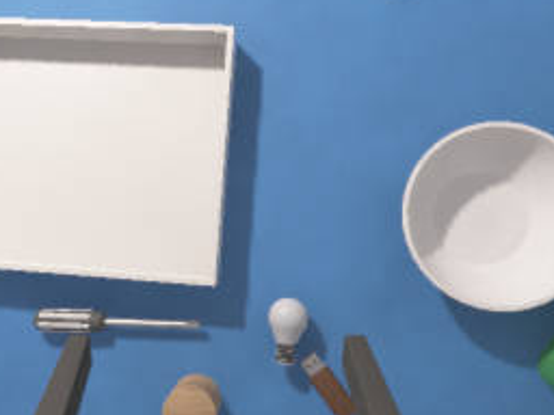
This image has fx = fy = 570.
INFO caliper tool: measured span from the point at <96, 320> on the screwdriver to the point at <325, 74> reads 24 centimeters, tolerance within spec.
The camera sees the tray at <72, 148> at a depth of 40.5 centimeters.
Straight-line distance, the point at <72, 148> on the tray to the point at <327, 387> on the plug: 24.9 centimeters.
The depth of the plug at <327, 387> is 38.8 centimeters.
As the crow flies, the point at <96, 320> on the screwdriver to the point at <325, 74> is 24 centimeters.
